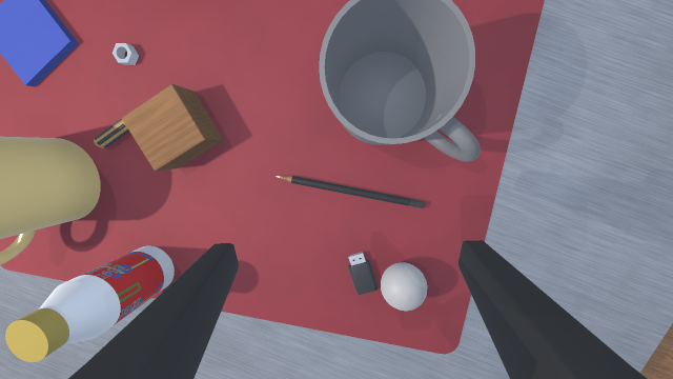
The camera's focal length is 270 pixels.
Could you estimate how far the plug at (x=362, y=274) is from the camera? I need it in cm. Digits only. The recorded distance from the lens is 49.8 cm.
49.8
